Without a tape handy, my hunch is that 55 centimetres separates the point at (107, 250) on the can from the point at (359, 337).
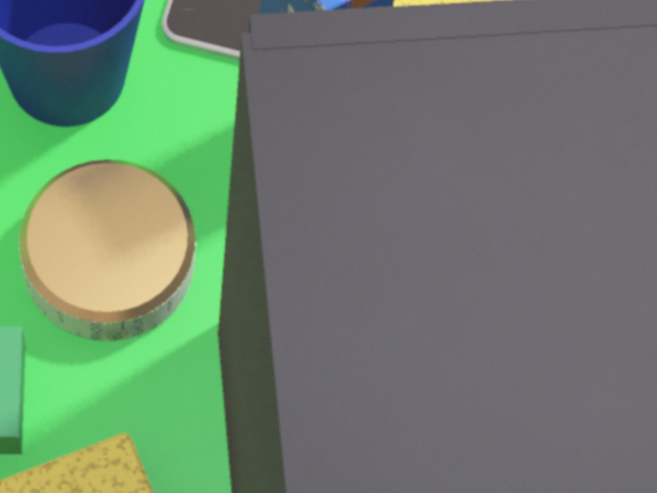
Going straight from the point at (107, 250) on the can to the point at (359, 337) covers 32.7 centimetres.
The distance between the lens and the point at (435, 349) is 67.4 centimetres.
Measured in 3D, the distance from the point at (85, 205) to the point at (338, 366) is 34.4 centimetres.
